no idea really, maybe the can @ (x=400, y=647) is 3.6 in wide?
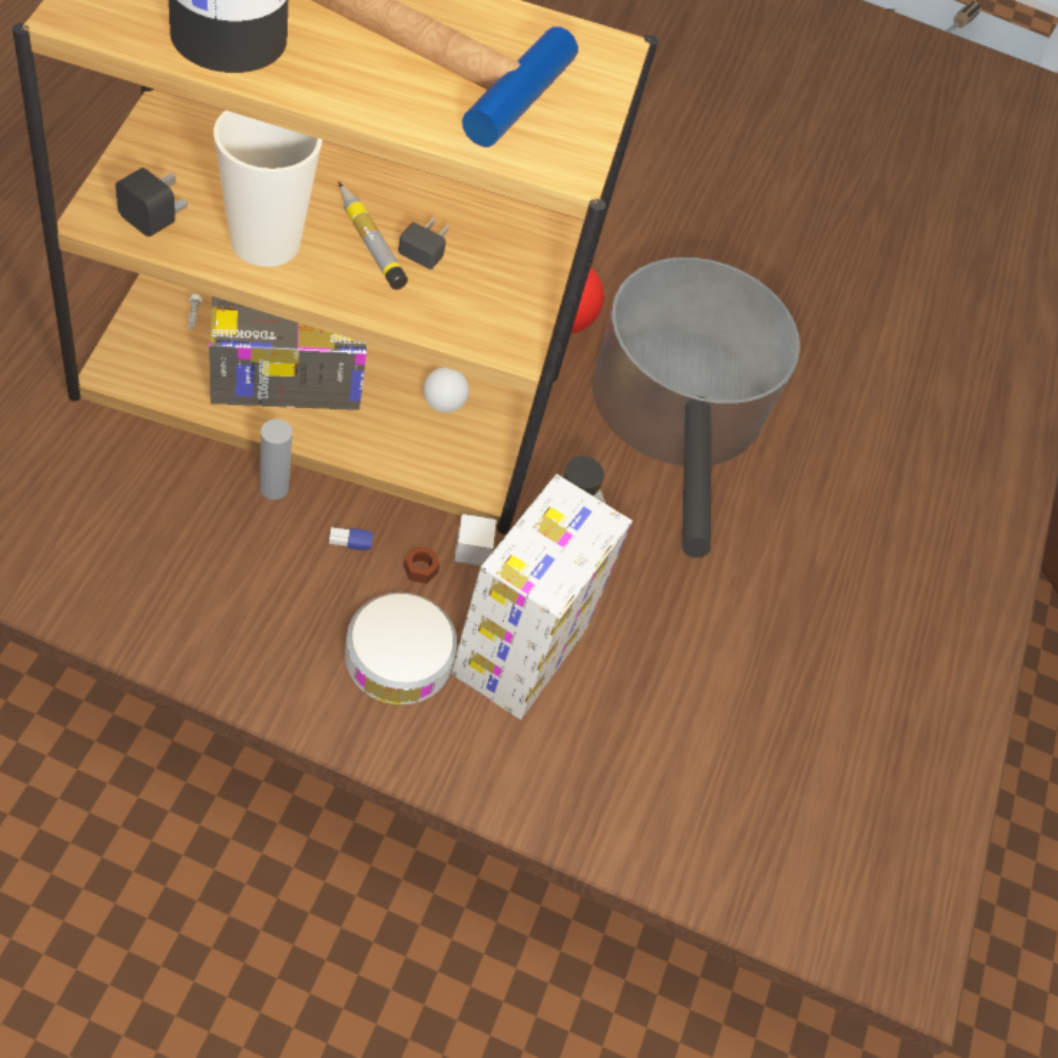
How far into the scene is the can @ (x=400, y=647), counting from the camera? 41.7 in
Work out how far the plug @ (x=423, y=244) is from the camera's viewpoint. 41.5 in
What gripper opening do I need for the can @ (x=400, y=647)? 3.3 in
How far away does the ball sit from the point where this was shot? 46.9 in
